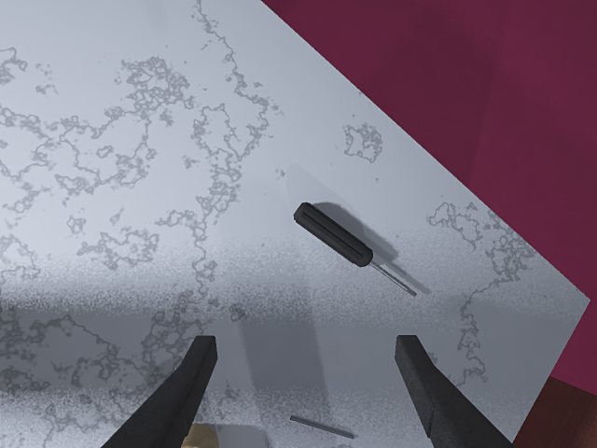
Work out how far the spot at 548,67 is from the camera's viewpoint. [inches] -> About 46.7in
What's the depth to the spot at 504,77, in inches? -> About 45in
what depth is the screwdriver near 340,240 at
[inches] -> About 9.3in
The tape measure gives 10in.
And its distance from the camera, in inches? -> 10in
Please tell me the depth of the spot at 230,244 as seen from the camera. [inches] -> About 10.2in
